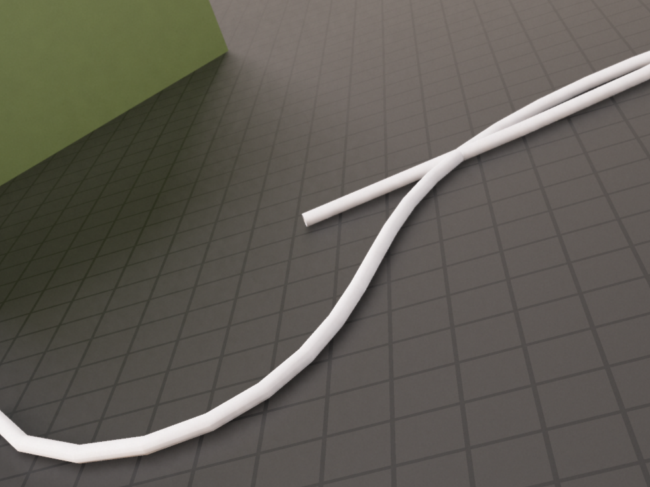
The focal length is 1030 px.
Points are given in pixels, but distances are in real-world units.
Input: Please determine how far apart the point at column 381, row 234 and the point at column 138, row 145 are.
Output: 0.178 metres
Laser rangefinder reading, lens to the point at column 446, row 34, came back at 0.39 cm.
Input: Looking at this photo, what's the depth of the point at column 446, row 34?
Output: That 0.39 cm doesn't fit this picture. I'd estimate 0.393 metres.
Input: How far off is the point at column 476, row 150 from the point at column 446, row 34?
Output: 0.127 metres
